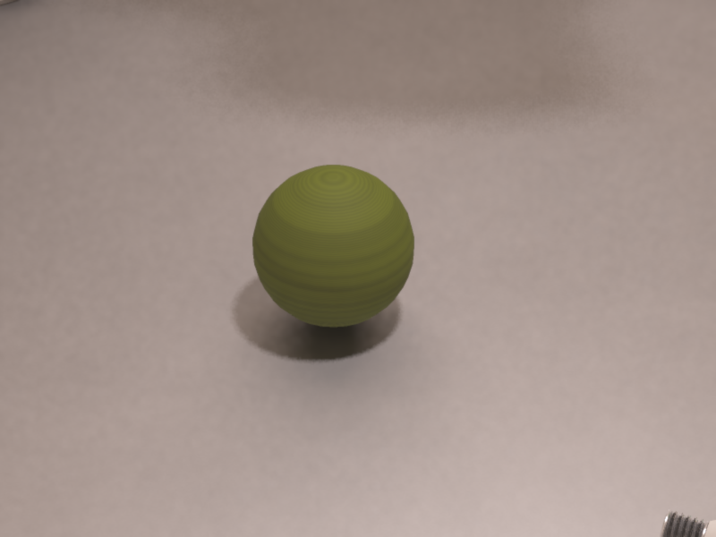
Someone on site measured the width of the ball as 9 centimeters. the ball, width 9 centimeters wide.
